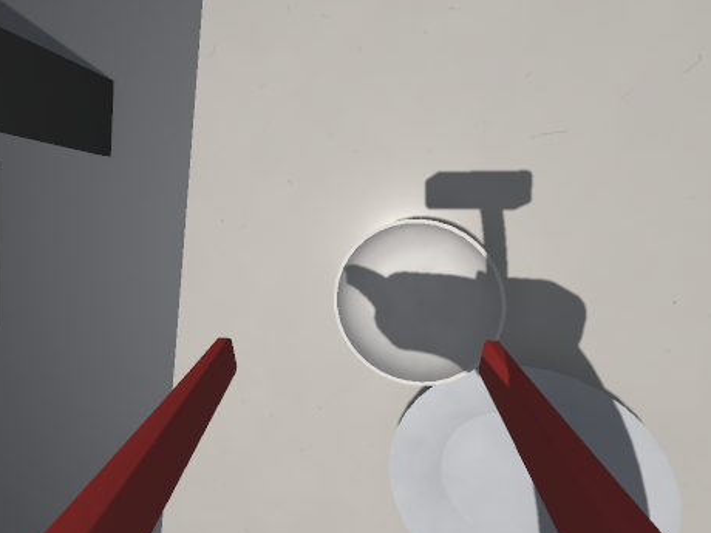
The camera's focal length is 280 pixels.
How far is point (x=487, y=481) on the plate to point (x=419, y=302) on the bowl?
6.7 inches
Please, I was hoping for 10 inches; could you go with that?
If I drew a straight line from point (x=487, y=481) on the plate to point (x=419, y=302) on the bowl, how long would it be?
6.7 inches
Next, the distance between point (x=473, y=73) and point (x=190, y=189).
11.6 inches
